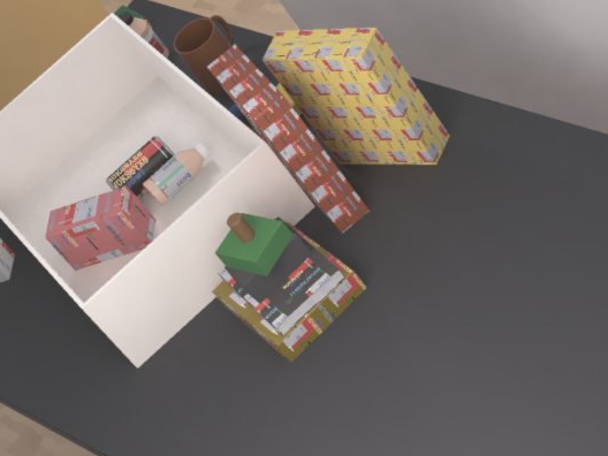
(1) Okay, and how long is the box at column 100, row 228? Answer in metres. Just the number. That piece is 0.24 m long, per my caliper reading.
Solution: 0.24
